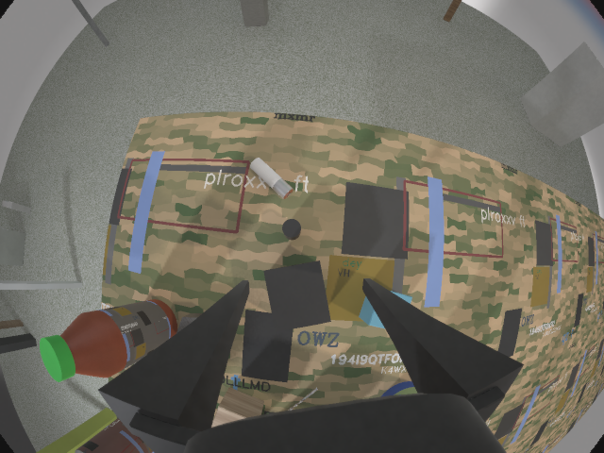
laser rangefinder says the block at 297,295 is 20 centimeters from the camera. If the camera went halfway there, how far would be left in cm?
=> 10 centimeters
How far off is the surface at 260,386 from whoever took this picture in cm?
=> 23 centimeters
